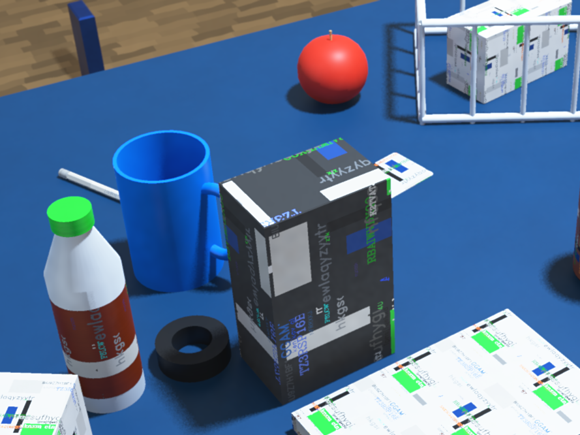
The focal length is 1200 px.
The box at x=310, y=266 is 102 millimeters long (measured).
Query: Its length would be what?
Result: 102 millimeters.
